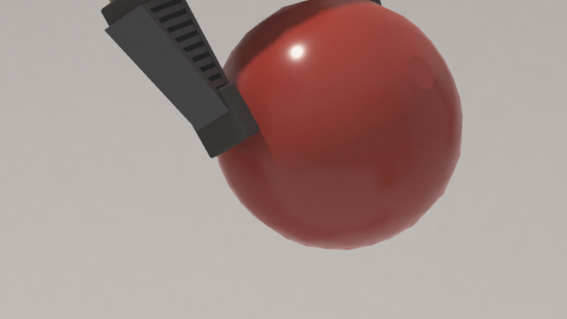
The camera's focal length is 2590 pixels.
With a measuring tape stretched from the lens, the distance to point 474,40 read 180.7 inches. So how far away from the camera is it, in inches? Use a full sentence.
Point 474,40 sits 180.7 inches from the camera.
